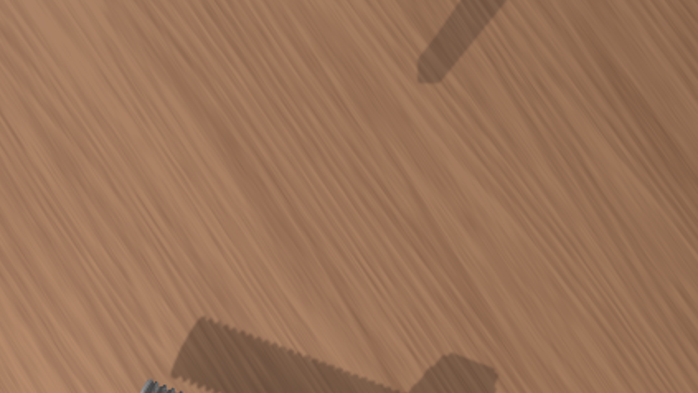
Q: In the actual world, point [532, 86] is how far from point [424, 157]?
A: 5.1 cm
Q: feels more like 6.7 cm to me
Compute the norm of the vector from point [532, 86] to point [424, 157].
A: 5.1 cm
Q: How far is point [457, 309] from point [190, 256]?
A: 10.7 cm
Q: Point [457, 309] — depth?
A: 29.4 cm
